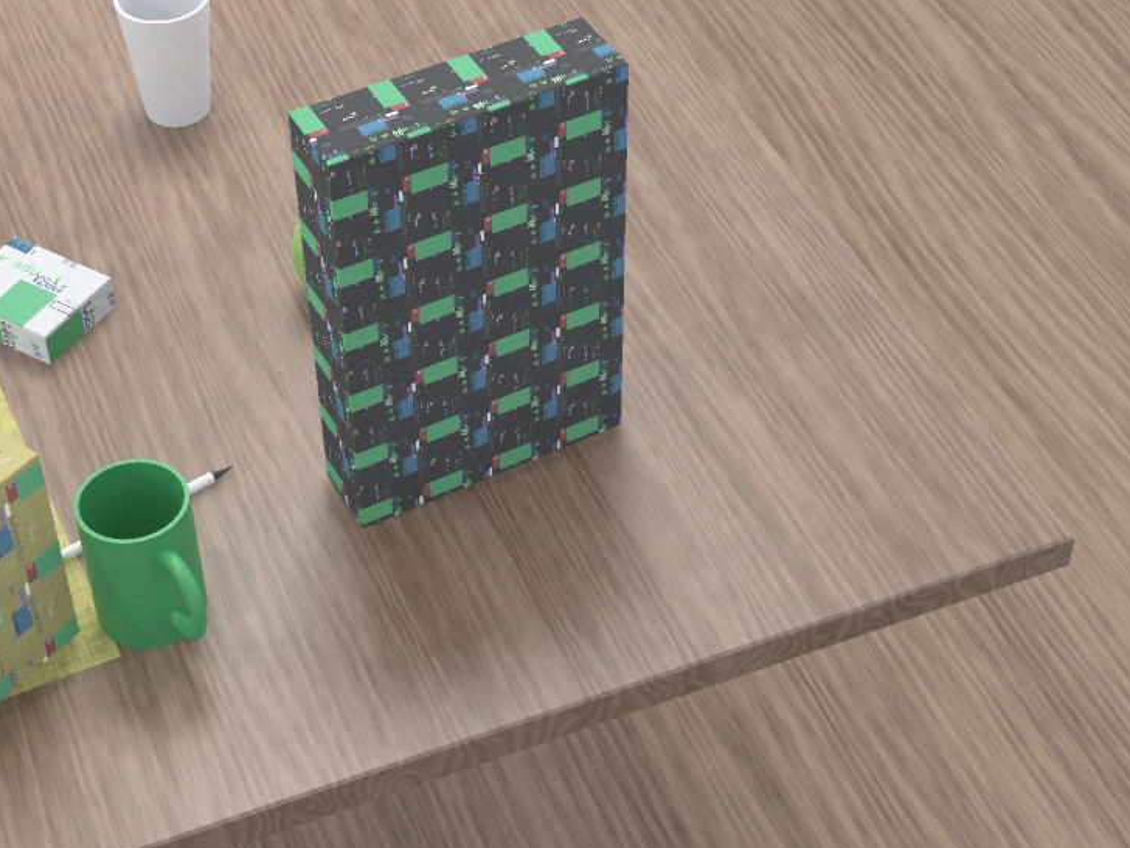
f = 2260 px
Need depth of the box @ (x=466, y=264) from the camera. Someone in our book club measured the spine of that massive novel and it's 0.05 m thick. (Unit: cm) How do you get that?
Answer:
Physical span ≈ 20.4 cm
Edge pixels: (308, 290), (623, 256)
Span in pixels = √((623 − 308)² + (290 − 256)²) = 317 px
Depth = focal length × physical span / span in pixels = 2260 × 20.4 / 317 = 145.4 cm
